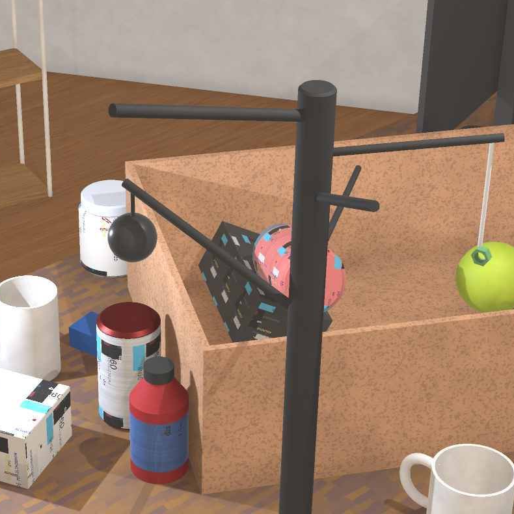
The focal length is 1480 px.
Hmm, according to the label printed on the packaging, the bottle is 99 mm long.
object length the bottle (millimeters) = 99
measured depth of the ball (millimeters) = 926
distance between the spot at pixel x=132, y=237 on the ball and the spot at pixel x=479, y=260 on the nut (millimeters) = 215
